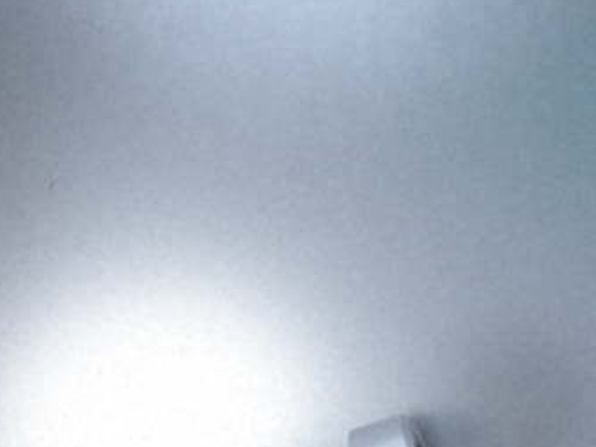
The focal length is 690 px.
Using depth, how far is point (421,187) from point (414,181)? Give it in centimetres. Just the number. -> 0.3
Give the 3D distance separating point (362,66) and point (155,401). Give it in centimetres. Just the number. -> 12.3
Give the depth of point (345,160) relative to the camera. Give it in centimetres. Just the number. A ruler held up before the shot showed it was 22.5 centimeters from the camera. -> 22.5
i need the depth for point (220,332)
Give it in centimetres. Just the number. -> 22.3
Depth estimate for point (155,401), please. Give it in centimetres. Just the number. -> 22.4
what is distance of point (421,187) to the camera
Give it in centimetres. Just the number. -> 21.6
